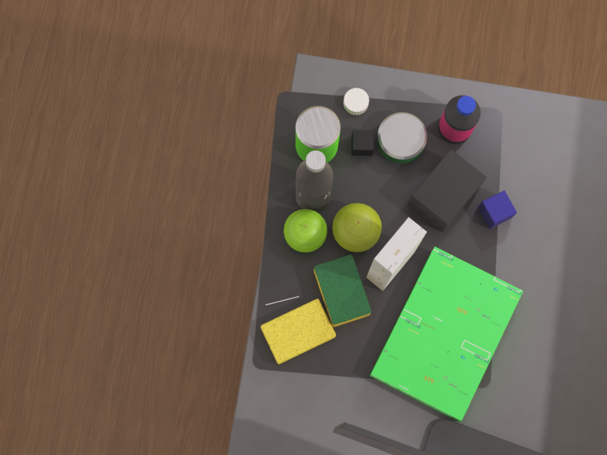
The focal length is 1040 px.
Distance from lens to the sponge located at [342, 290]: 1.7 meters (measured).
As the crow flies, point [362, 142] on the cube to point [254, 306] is 0.3 meters.
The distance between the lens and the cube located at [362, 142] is 1.8 meters.
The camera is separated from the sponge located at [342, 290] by 1.7 meters.
